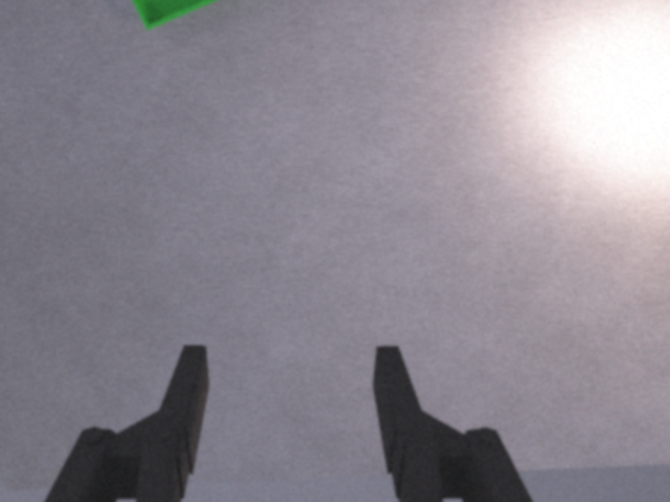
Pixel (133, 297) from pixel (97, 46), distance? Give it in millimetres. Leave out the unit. 233
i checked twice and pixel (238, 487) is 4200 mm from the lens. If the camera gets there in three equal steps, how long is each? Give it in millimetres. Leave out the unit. 1400
